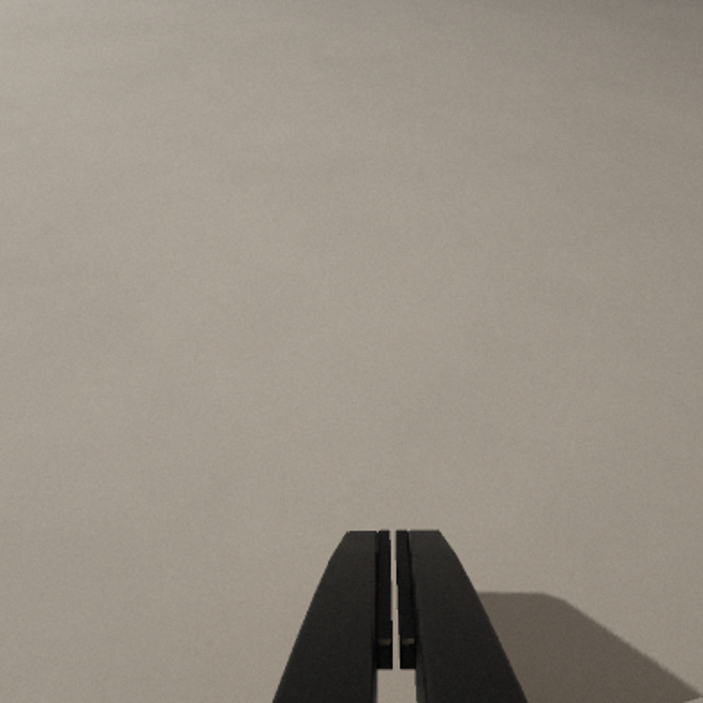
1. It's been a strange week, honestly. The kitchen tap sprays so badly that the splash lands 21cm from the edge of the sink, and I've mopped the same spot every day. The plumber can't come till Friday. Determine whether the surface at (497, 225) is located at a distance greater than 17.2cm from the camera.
Yes.
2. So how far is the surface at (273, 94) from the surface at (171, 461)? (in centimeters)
Around 24.3cm, point to point.
